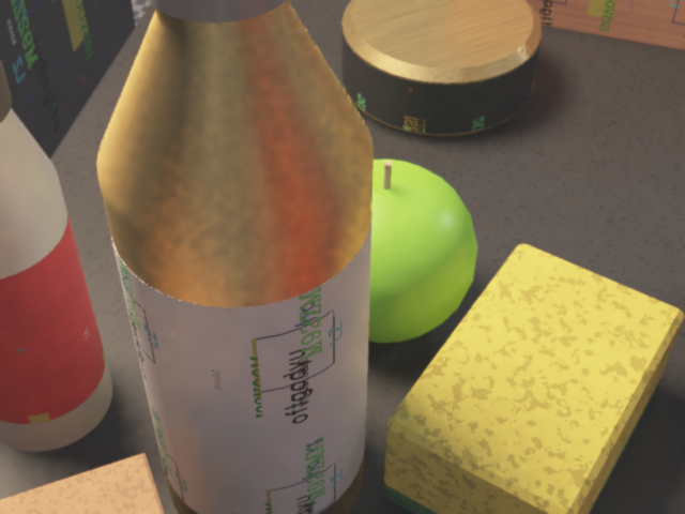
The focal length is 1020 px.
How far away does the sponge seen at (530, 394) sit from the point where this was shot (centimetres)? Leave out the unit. 29.1
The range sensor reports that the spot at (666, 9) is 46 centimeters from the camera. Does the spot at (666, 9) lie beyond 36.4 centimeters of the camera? Yes
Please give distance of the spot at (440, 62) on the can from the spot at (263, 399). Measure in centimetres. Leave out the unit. 20.7
